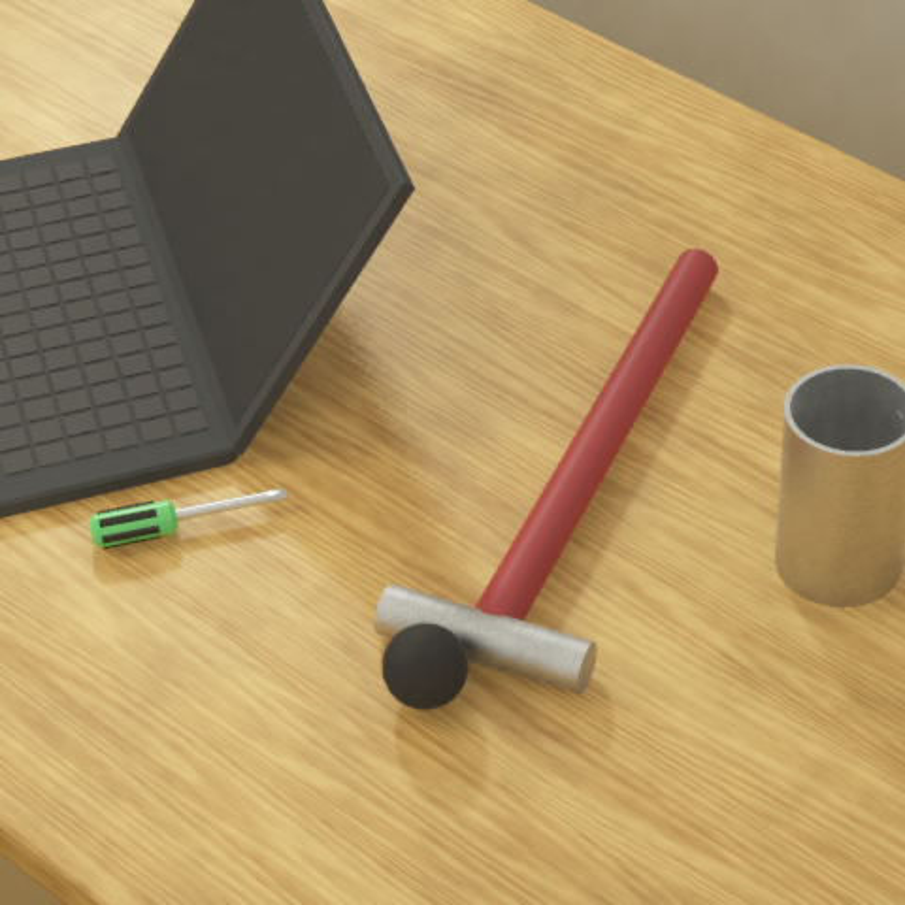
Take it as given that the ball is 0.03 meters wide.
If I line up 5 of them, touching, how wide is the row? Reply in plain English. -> It works out to 0.15 meters.
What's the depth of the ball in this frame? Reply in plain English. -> 0.91 meters from the camera.
